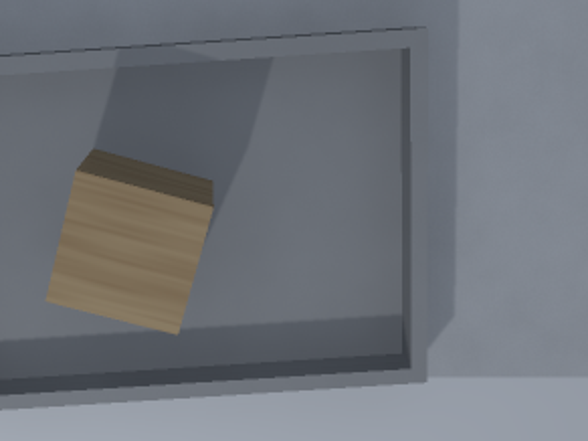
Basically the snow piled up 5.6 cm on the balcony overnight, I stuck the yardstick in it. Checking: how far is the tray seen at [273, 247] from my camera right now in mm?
341 millimetres
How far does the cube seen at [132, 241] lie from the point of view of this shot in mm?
289 millimetres
